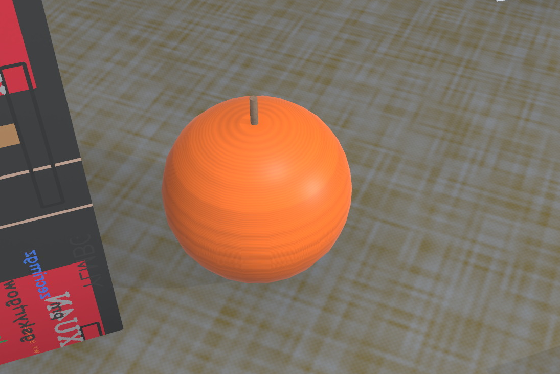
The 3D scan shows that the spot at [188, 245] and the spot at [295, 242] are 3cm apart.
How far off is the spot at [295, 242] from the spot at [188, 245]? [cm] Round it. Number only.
3

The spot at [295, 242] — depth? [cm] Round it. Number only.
21

